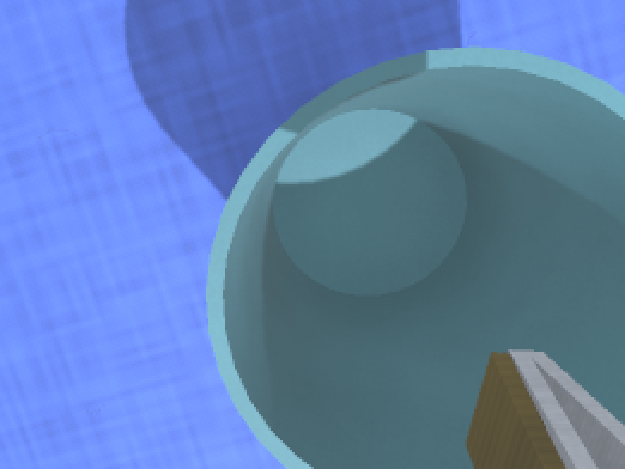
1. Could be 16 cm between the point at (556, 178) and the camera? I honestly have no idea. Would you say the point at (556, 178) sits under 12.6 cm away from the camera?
Nope.
